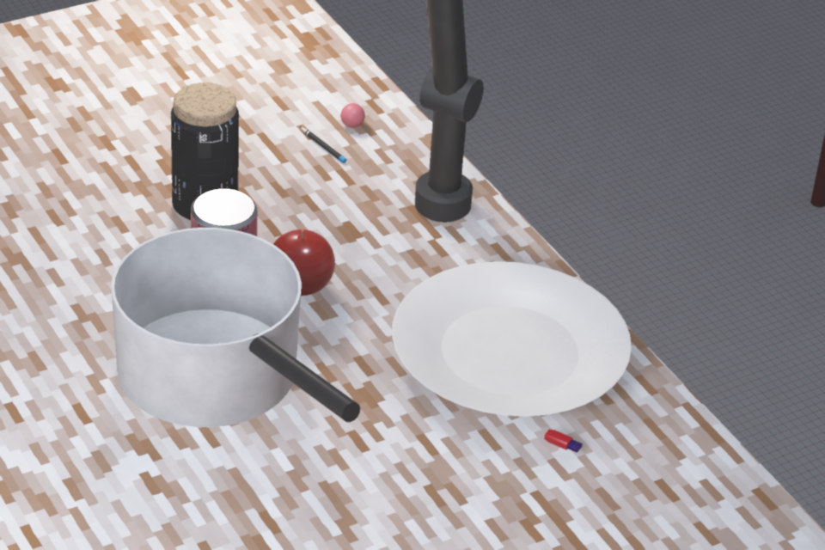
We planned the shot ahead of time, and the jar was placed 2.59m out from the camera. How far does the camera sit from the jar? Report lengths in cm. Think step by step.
Distance from the camera = 259.0 cm (from the question)
So the depth is 259.0 cm.
